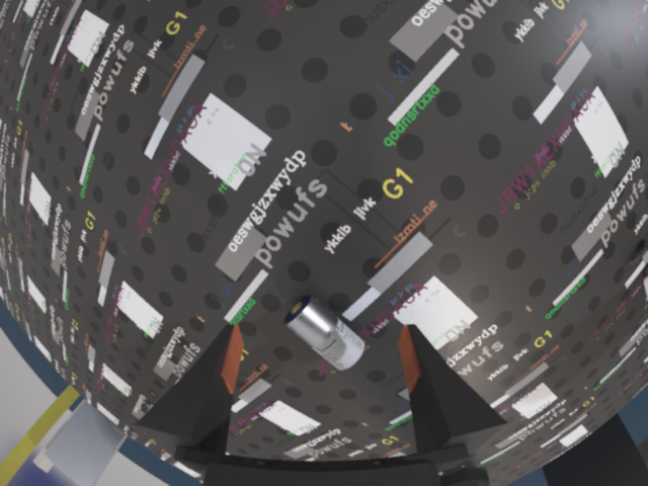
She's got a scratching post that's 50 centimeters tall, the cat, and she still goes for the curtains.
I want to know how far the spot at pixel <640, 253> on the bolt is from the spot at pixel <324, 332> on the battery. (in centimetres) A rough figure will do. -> 27 centimeters
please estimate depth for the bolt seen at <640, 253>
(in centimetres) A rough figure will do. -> 13 centimeters
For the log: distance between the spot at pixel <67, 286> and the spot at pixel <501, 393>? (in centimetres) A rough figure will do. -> 47 centimeters
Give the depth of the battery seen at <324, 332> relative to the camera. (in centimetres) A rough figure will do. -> 17 centimeters
